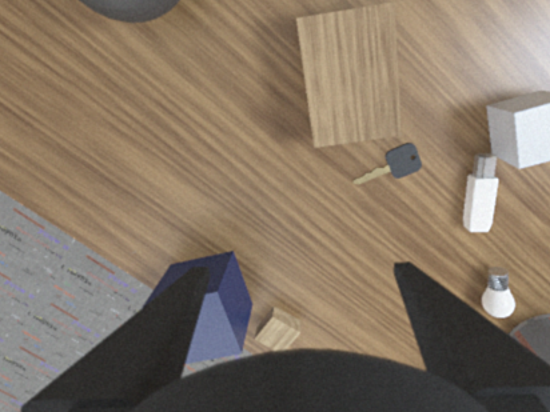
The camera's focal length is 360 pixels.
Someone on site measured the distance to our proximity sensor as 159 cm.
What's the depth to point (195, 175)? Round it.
26 cm
